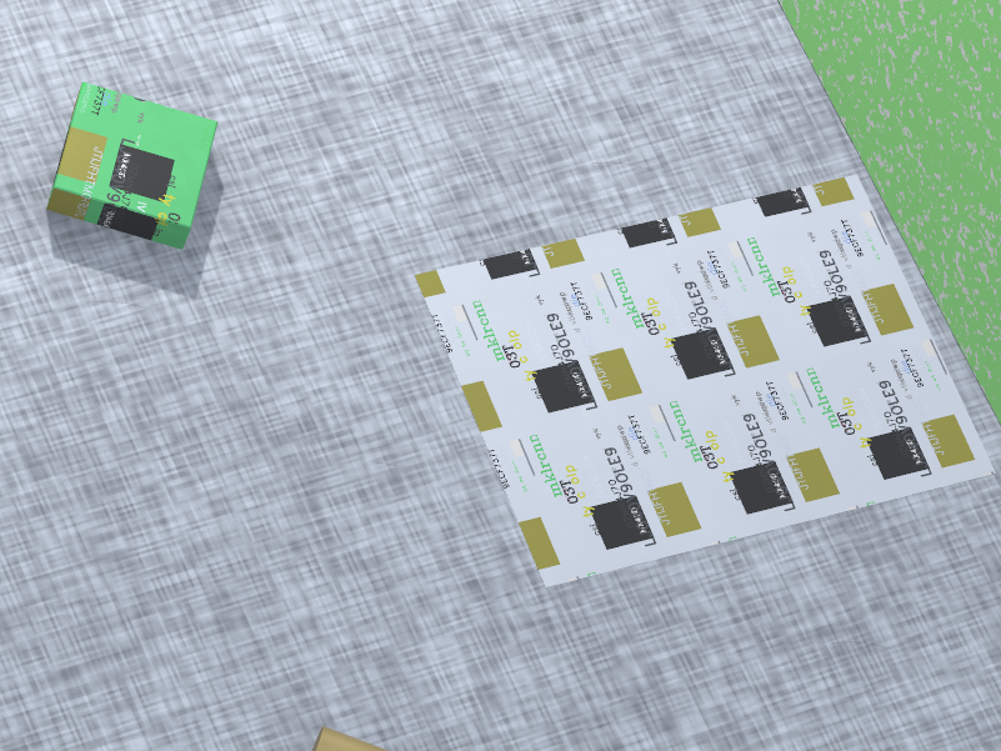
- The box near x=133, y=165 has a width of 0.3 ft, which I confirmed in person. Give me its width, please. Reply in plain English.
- In reality, the box near x=133, y=165 is 0.3 ft wide.
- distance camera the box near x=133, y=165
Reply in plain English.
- The box near x=133, y=165 has a depth from the camera of 9.8 ft.
